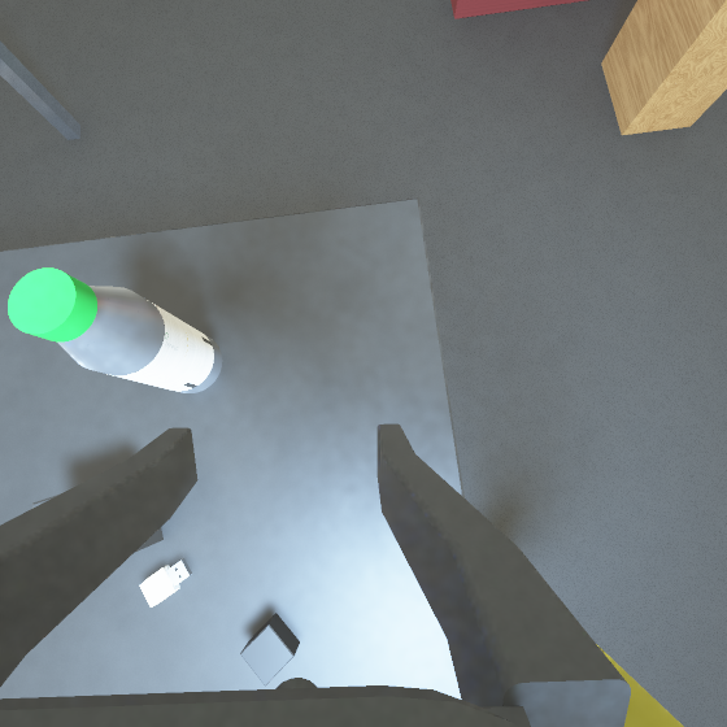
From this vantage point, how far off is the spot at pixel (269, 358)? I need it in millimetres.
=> 296 mm or so.
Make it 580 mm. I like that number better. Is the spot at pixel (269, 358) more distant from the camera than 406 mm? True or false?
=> false
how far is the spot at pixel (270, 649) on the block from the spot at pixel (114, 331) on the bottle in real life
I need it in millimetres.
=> Somewhere around 208 mm.
